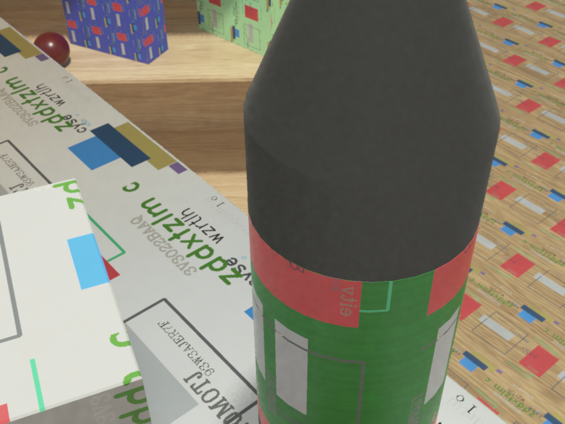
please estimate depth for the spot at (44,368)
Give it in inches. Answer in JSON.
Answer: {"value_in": 11}
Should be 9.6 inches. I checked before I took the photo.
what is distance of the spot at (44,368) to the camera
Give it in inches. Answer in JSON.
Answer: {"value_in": 9.6}
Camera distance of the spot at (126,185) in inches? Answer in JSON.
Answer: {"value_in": 17}
